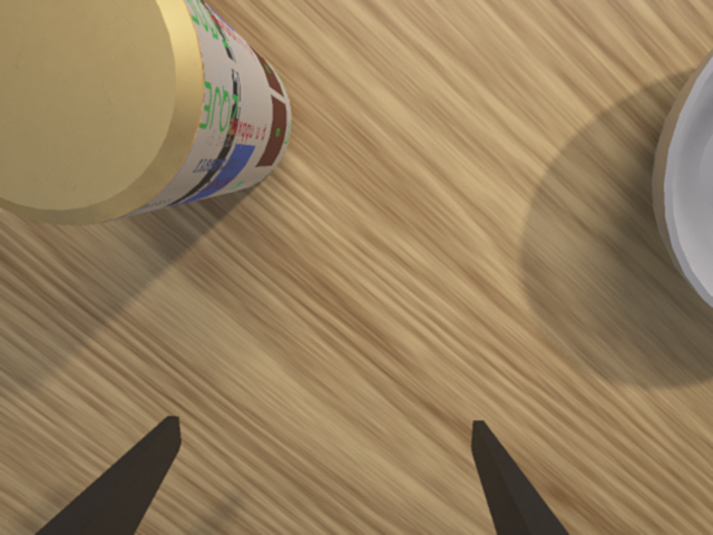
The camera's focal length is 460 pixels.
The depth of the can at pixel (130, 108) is 9 centimeters.
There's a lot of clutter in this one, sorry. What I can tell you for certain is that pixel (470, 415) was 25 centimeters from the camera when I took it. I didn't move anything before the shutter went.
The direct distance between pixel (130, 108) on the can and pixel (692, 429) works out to 30 centimeters.
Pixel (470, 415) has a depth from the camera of 25 centimeters.
